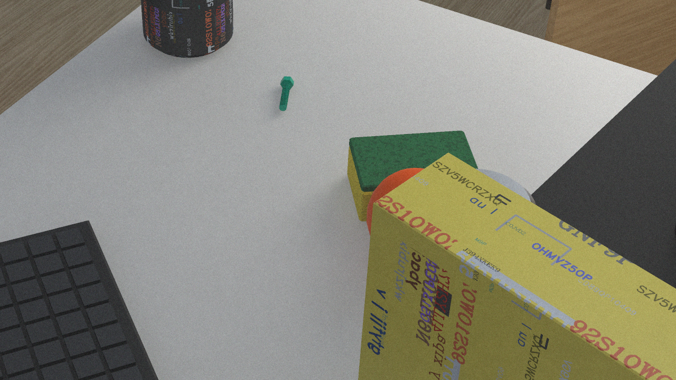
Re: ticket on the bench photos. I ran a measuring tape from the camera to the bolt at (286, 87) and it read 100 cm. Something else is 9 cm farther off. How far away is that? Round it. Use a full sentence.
Going by the figure you gave, it's 109 cm.
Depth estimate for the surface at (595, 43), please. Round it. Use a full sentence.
The range from the camera to the surface at (595, 43) is 184 cm.
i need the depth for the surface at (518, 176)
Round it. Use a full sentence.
The surface at (518, 176) sits 94 cm from the camera.
